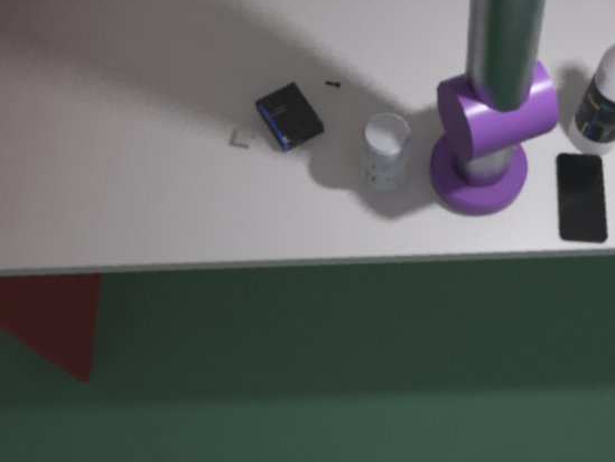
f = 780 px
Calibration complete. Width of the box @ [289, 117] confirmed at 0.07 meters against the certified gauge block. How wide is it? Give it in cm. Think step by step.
Real size = 7.0 cm, as given
Answer: 7.0 cm
